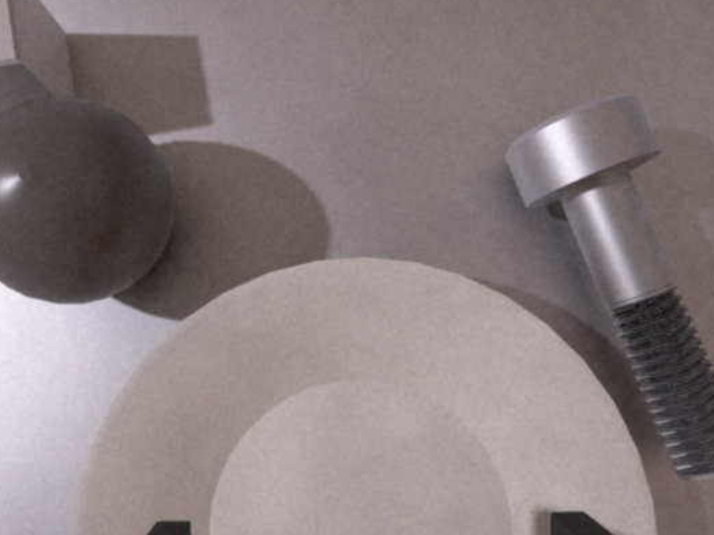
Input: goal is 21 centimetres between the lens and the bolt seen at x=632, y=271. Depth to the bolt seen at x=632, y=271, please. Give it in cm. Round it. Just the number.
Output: 19
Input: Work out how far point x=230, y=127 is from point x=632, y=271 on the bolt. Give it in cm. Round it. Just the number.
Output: 13
